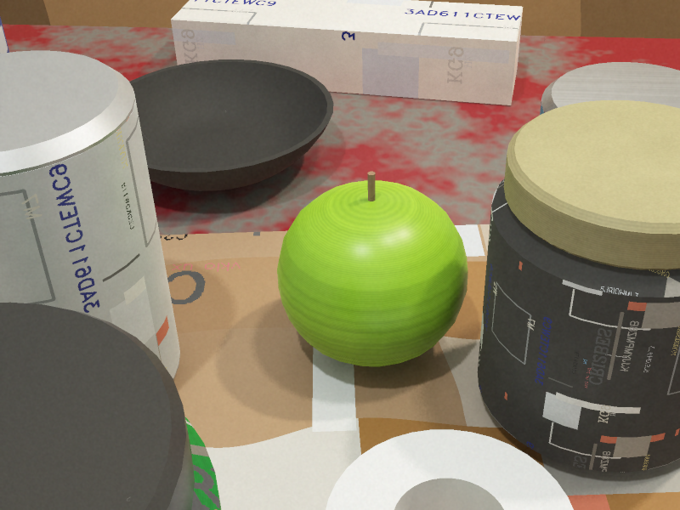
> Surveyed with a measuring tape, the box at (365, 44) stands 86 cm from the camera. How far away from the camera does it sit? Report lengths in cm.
86 cm
